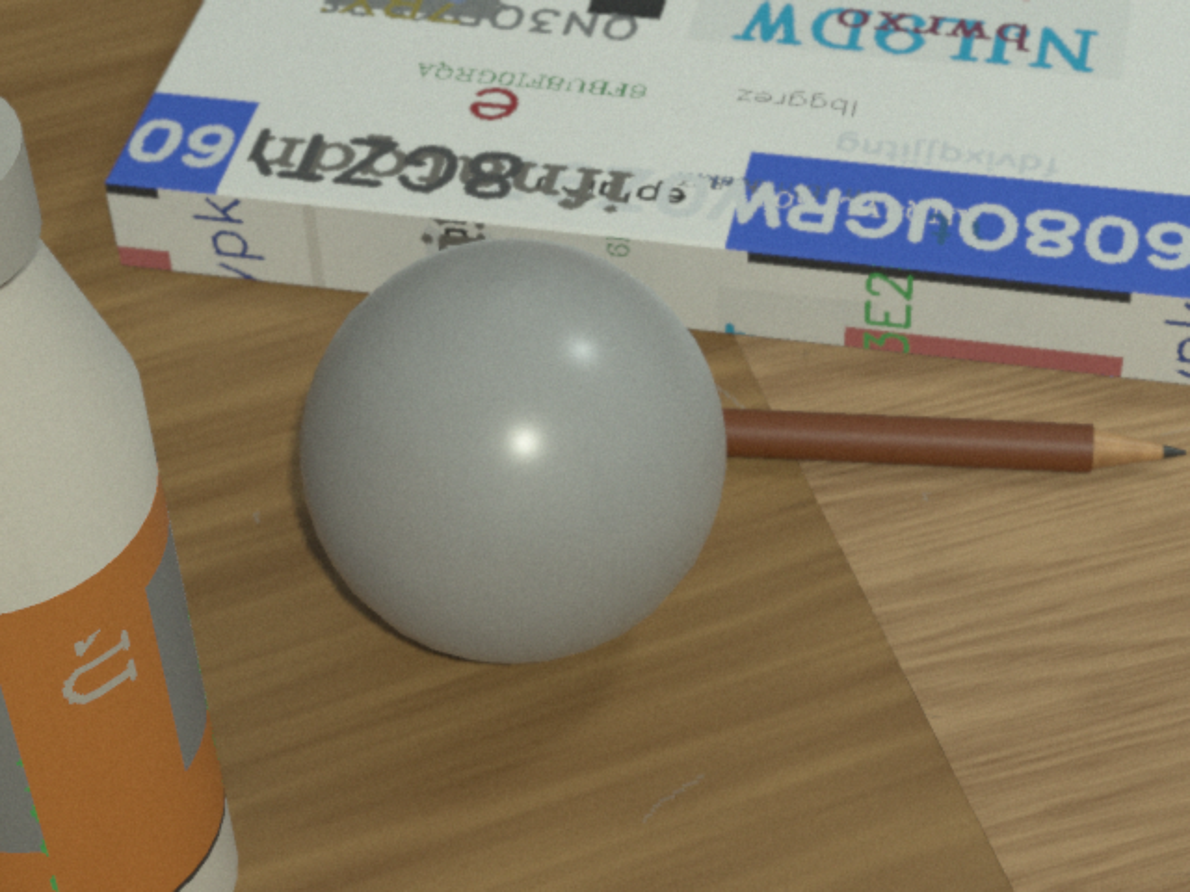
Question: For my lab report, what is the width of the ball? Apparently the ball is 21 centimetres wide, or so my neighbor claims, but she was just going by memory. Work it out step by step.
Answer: Depth ≈ 41.7 cm
Opposite edges: (300, 450), (724, 450)
Span in the image = 724 − 300 = 424 px
Focal length ≈ 2730 px
Actual span = depth × span in the image ÷ focal length = 41.7 × 424 ÷ 2730 = 6.5 cm
